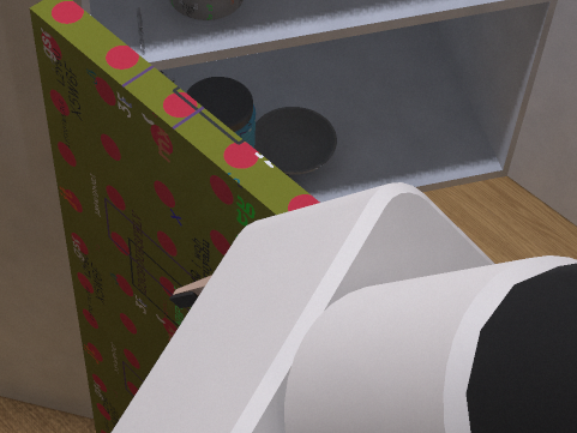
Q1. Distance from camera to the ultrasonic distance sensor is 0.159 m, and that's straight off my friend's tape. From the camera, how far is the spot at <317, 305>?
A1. approx. 0.27 m

